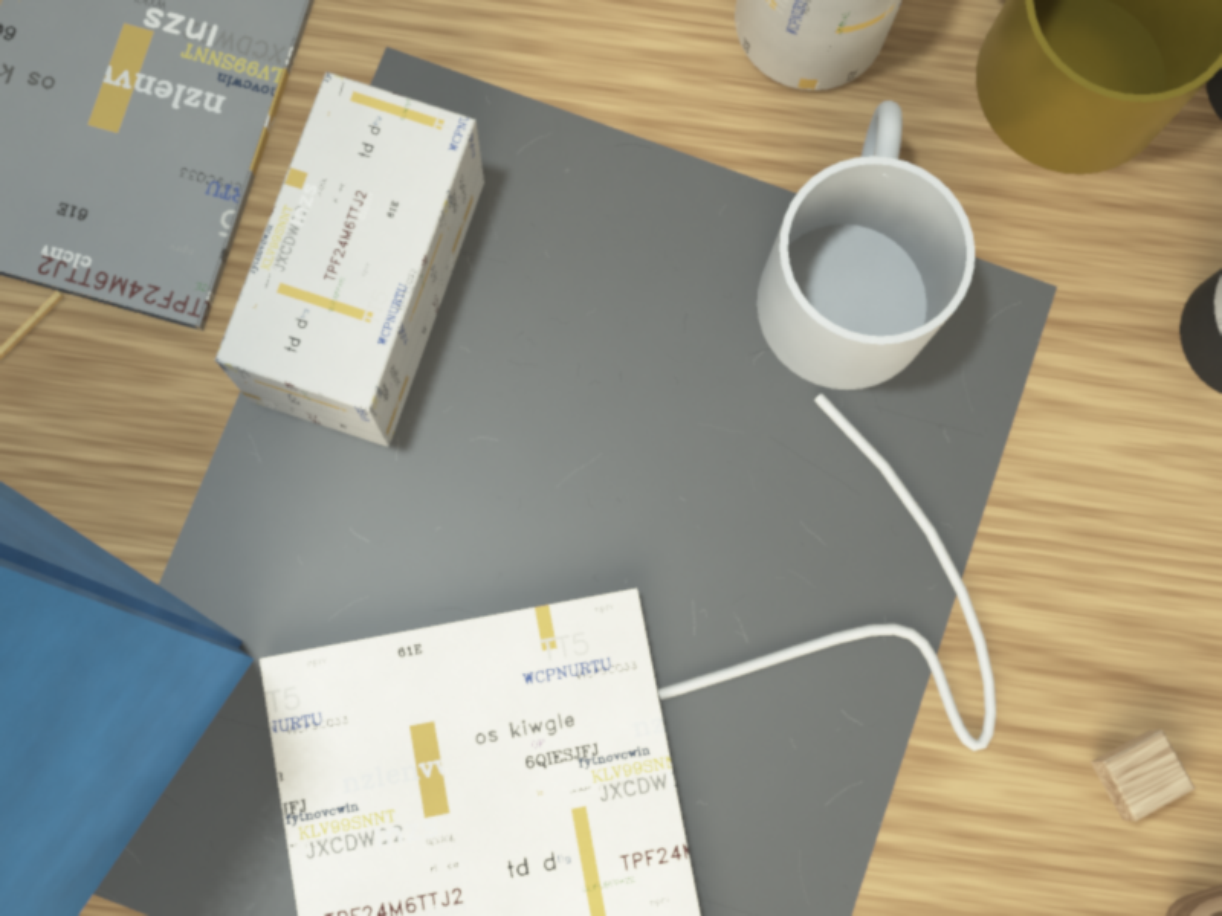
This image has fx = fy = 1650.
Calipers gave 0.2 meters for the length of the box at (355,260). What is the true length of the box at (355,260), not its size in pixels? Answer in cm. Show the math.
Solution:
Real span: about 20.0 cm (as stated)
Answer: 20.0 cm
